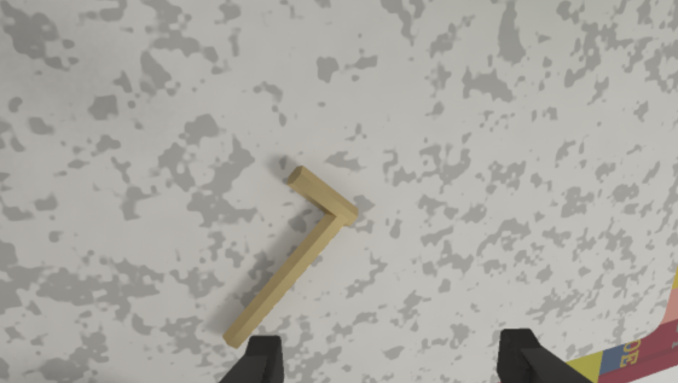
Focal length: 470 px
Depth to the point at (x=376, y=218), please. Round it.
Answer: 19 centimeters
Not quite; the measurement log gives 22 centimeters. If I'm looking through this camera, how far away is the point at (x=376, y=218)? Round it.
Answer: 22 centimeters
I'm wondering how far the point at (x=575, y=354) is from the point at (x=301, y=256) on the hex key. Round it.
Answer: 21 centimeters
